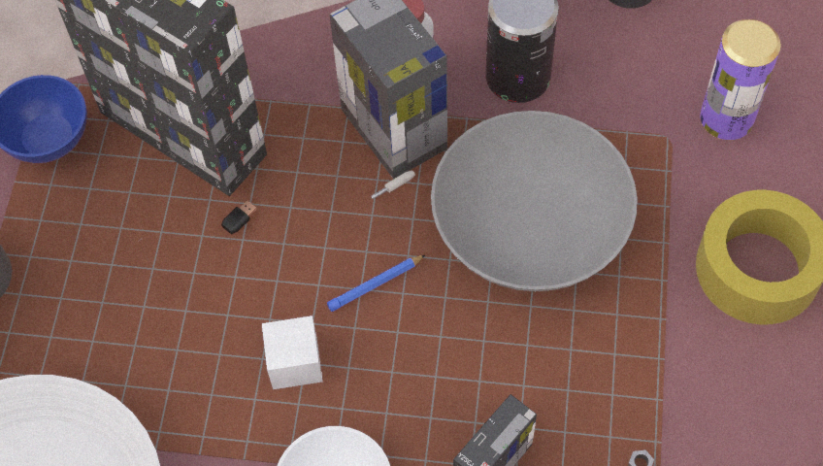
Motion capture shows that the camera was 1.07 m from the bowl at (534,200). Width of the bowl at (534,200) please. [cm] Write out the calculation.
Distance ≈ 107.0 cm (as stated)
Edges: (431, 200), (636, 200)
Size in the image = 636 - 431 = 205 px
Focal length ≈ 1380 px
Physical size = distance · size in the image / focal length = 107.0 · 205 / 1380 = 15.9 cm
